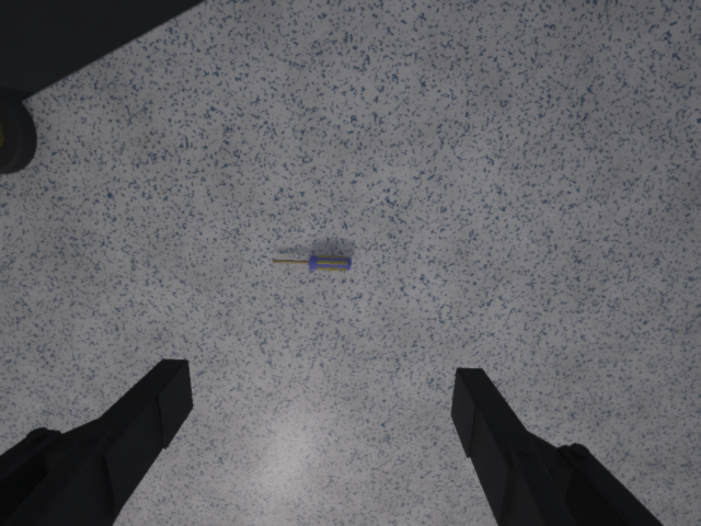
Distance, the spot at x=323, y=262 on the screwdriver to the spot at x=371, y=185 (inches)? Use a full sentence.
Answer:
Between the spot at x=323, y=262 on the screwdriver and the spot at x=371, y=185, the distance is 3.9 in.
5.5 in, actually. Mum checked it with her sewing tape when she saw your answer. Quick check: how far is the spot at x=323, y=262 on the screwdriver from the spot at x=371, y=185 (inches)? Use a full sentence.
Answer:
In the real scene, the spot at x=323, y=262 on the screwdriver and the spot at x=371, y=185 are separated by 5.5 in, point to point.
